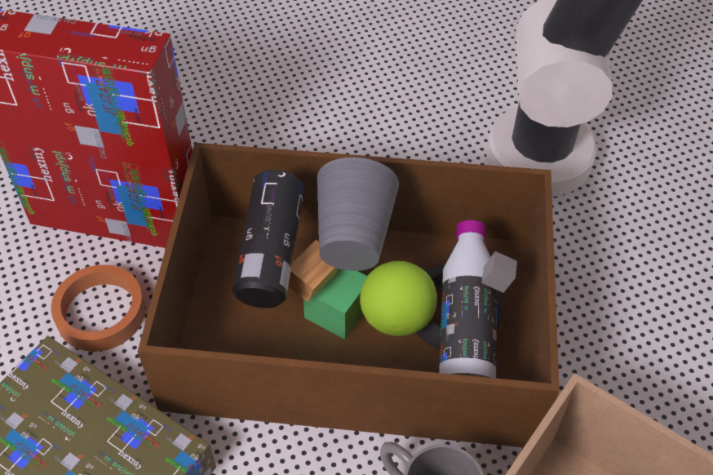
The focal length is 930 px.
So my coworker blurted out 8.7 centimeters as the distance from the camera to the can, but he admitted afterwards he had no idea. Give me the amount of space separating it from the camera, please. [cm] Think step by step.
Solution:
Physical size ≈ 14.0 cm
Endpoints: (256, 306), (283, 171)
Size in pixels = √((283 - 256)² + (306 - 171)²) = 138 px
Distance from the camera = focal length × physical size / size in pixels = 930 × 14.0 / 138 = 94.3 cm
